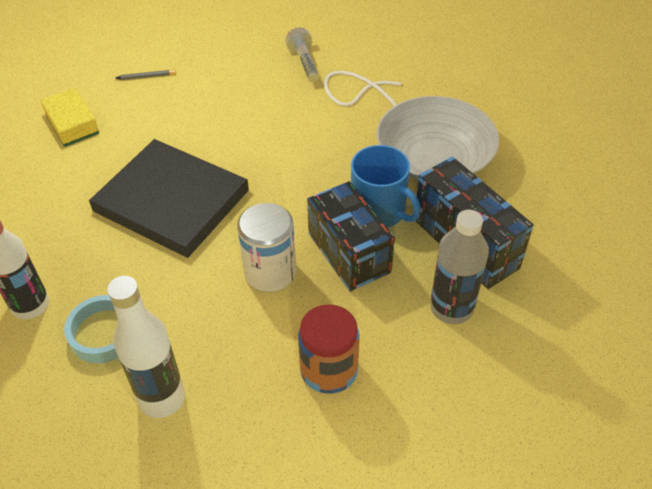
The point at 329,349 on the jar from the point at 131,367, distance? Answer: 8.8 in
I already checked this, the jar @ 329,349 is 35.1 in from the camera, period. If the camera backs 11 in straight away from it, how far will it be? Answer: 46.1 in
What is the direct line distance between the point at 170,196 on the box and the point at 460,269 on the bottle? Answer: 18.1 in
